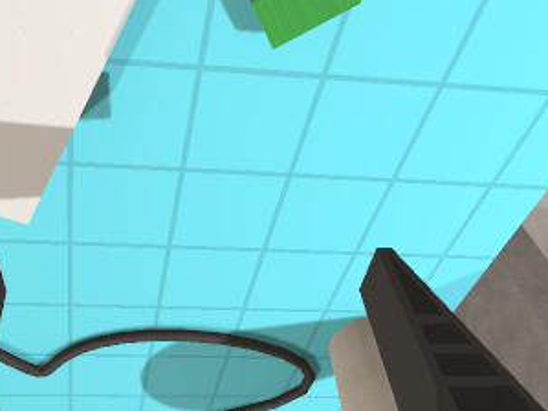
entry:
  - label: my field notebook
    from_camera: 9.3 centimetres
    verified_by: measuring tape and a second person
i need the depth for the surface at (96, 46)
About 13.7 centimetres
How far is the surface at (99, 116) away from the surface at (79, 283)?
About 9.3 centimetres
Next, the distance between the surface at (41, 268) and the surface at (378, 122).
About 15.5 centimetres
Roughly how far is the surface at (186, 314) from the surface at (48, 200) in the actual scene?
About 9.9 centimetres
